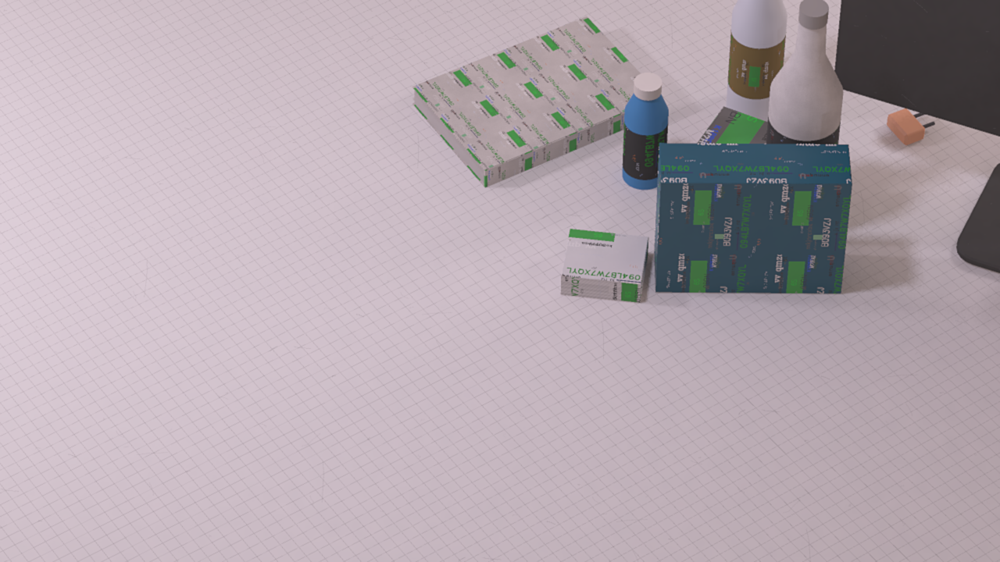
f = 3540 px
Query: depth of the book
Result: Looks like 3.9 meters.
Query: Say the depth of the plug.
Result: Maybe 3.9 meters.
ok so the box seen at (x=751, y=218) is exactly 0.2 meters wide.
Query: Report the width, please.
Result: 0.2 meters
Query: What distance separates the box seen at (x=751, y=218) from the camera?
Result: The depth is 3.7 meters.
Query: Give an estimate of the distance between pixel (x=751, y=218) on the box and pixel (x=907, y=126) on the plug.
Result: Straight line: 0.3 meters.
